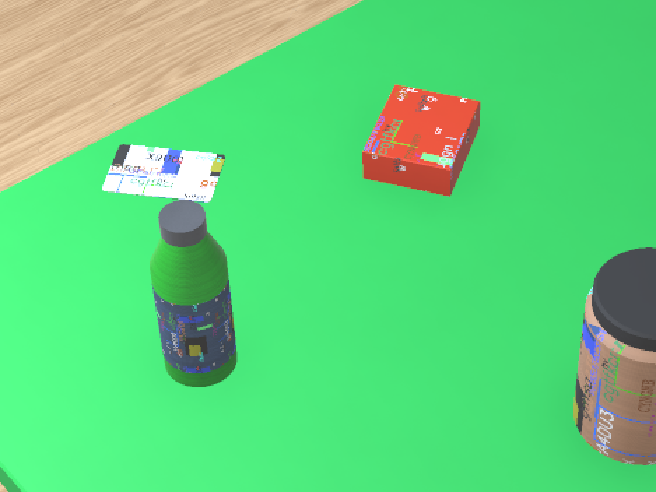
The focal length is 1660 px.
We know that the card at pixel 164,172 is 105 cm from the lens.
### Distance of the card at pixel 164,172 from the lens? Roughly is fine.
105 cm, as you mentioned.

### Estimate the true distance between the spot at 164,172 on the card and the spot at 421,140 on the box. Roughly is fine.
Straight line: 16 cm.

